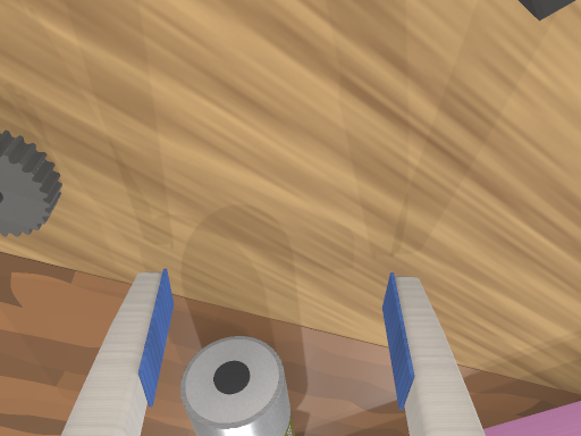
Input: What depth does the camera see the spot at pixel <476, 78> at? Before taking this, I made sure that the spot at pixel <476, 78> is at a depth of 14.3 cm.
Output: 14.3 cm
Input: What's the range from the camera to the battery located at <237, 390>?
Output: about 19.7 cm
